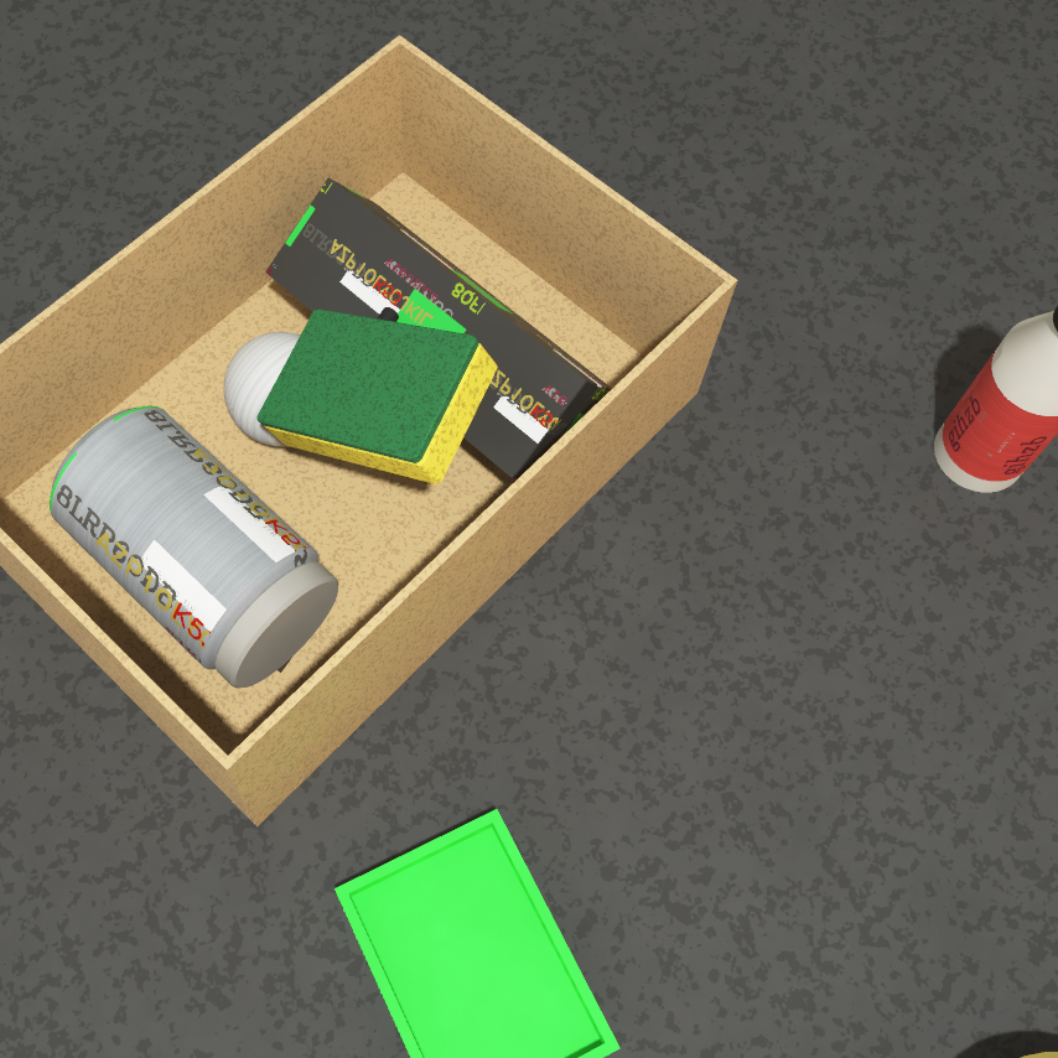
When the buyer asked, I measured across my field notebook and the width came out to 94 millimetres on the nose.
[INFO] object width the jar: 80 millimetres
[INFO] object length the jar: 156 millimetres
